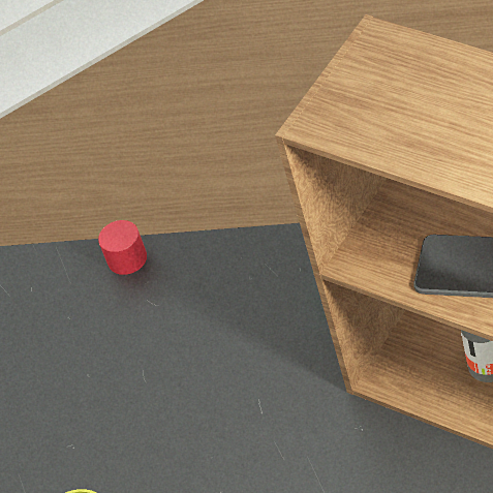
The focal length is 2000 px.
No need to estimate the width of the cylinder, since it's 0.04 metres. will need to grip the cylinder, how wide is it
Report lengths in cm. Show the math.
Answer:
Actual size = 4.0 cm, as given
There's nothing to calculate: the width is 4.0 cm.
